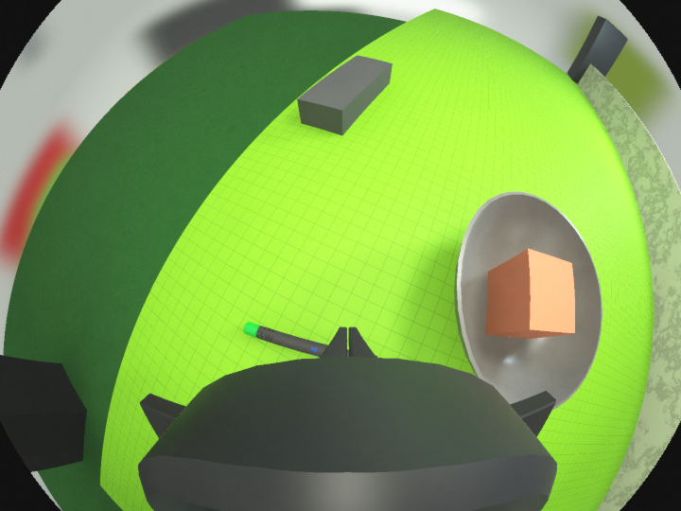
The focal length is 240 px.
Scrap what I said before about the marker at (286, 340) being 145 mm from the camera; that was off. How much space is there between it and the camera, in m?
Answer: 0.172 m
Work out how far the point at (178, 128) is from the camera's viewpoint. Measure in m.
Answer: 1.41 m
